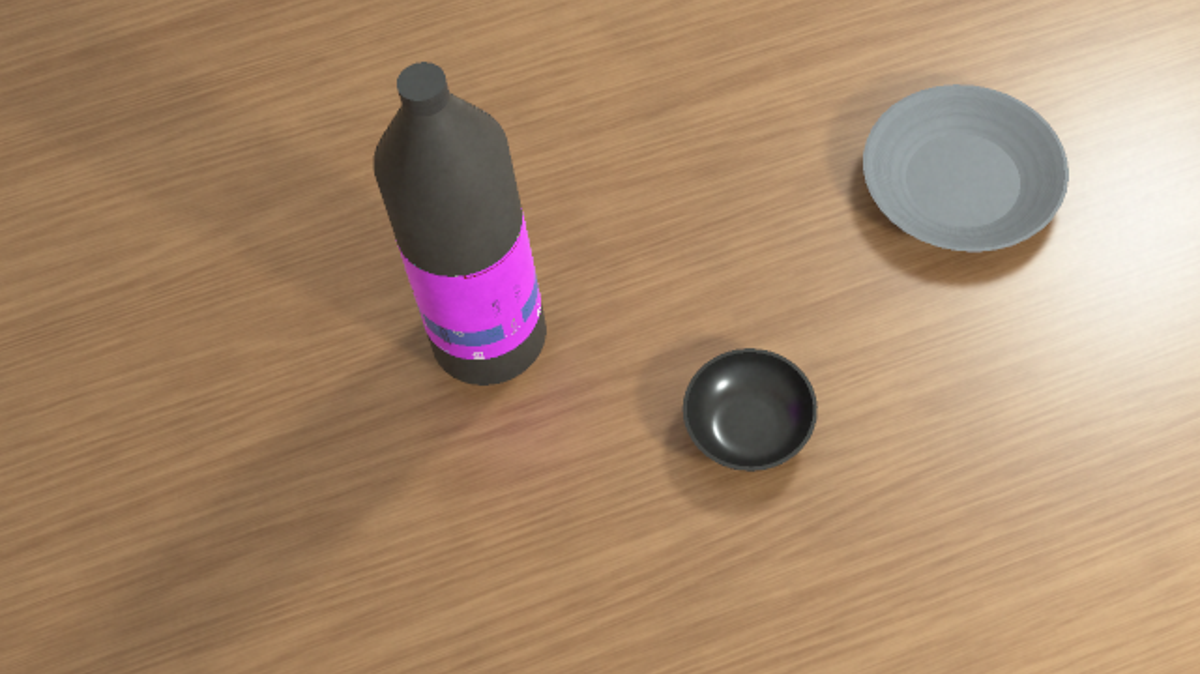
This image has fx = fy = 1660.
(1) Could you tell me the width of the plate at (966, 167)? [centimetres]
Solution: 15.9 centimetres.
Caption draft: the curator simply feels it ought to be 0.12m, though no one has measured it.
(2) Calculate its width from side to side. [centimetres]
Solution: 15.9 centimetres.
